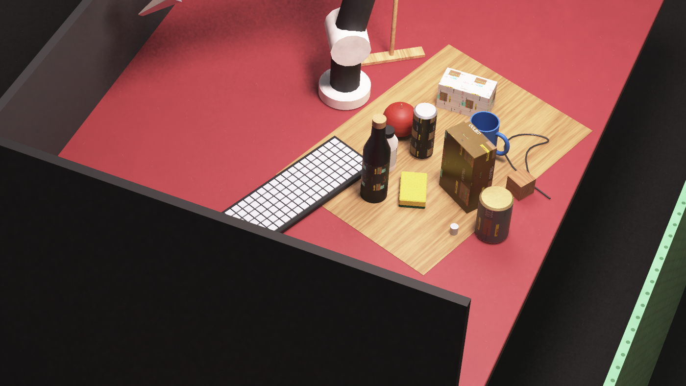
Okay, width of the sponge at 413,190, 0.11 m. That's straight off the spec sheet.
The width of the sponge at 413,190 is 0.11 m.
